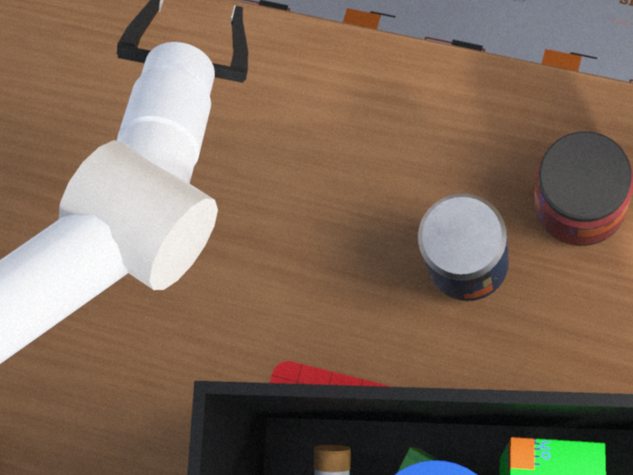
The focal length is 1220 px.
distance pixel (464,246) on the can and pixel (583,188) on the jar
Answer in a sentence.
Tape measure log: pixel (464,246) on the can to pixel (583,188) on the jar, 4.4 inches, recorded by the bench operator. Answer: A straight line from pixel (464,246) on the can to pixel (583,188) on the jar would be 4.4 inches long.
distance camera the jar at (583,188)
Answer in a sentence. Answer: In camera coordinates, the jar at (583,188) has a depth of 39.9 inches.
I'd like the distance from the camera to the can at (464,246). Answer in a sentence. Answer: Along the camera's viewing axis, the can at (464,246) is 39.6 inches out.
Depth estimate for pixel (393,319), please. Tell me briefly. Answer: The camera is separated from pixel (393,319) by 43.8 inches.
